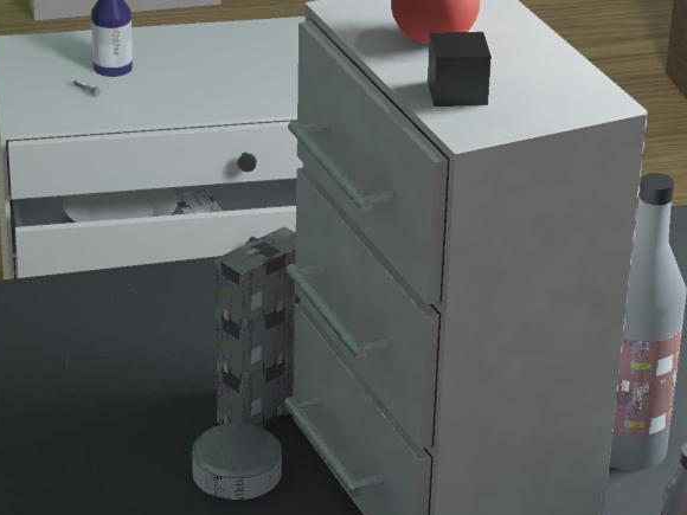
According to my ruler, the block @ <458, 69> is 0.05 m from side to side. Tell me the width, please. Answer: 0.05 m
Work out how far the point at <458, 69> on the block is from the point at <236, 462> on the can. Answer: about 0.48 m
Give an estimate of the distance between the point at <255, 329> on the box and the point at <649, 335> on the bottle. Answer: about 0.36 m
